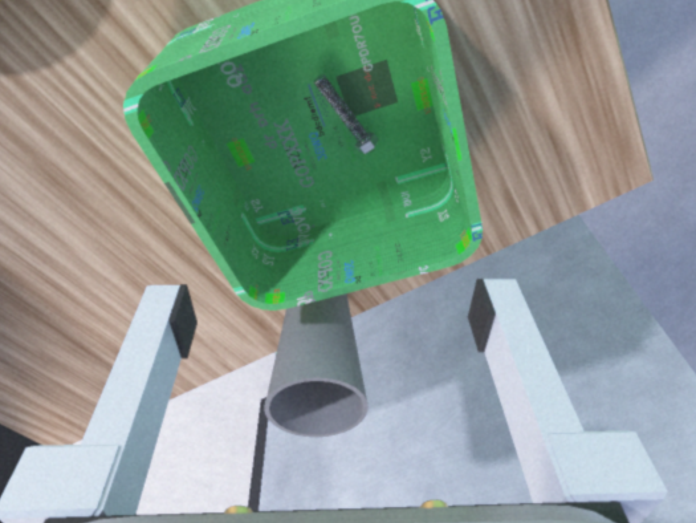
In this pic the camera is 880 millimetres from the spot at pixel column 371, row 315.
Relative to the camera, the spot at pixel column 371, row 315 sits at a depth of 880 millimetres.
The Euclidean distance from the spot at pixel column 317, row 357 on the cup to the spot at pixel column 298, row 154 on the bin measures 122 millimetres.
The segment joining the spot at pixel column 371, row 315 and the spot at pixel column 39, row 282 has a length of 603 millimetres.
